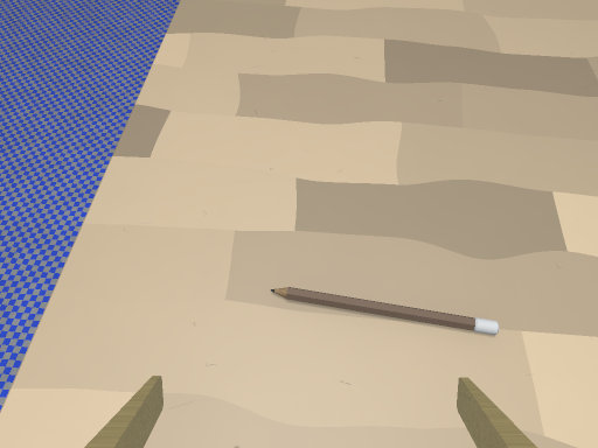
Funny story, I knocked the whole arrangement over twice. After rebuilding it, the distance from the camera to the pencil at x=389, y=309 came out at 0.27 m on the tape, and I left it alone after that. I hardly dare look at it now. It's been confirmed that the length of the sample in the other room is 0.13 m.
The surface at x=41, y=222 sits 1.39 m from the camera.
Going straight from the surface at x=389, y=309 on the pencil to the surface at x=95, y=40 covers 2.07 m.
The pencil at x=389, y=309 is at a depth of 0.27 m.
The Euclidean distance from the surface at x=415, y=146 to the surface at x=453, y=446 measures 0.22 m.
